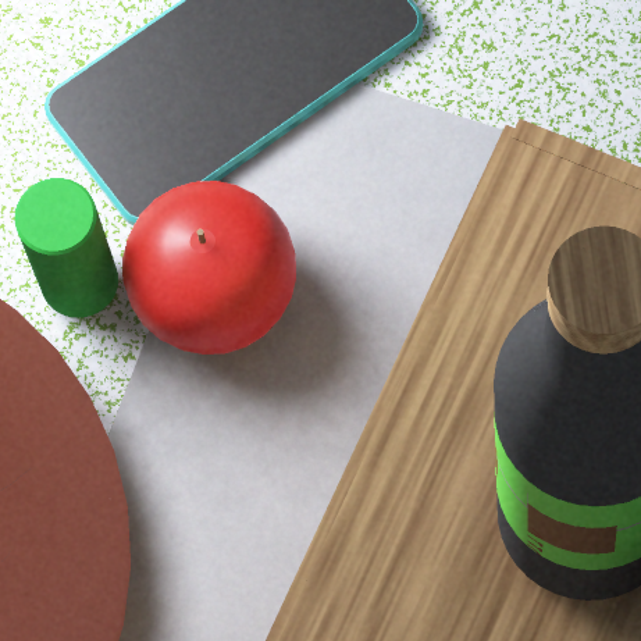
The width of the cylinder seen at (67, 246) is 29 millimetres.
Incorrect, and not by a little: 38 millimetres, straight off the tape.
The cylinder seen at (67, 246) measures 38 millimetres across.
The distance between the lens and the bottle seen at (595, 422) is 1276 millimetres.
